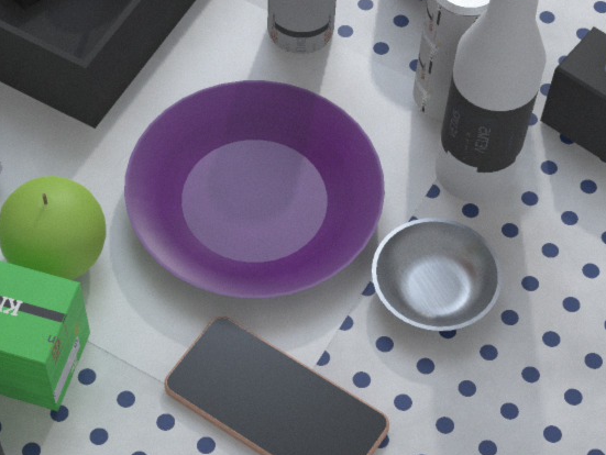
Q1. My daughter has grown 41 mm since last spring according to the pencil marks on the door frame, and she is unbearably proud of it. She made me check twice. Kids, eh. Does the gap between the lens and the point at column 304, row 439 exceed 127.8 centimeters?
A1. nope

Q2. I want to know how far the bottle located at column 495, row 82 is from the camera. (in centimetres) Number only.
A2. 98.9

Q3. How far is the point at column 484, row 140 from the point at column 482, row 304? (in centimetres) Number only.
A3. 11.6

